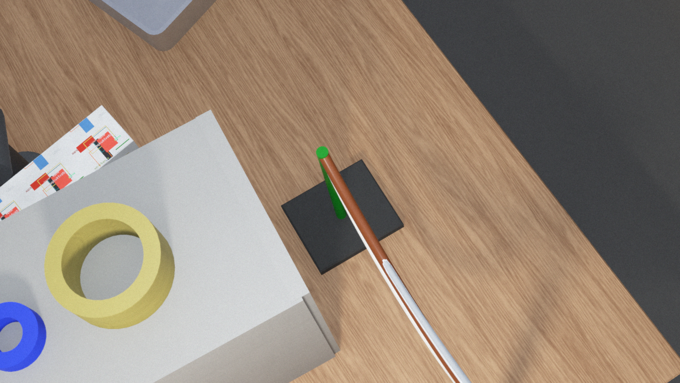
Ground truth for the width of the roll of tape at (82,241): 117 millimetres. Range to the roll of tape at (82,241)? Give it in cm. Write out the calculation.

Real size ~ 11.7 cm (your figure)
Opposite edges: (64, 221), (154, 312)
Size in pixels = sqrt((154 - 64)**2 + (312 - 221)**2) = 128 px
Focal length ~ 950 px
Distance from the camera = focal length * real size / size in pixels = 950 * 11.7 / 128 = 86.8 cm
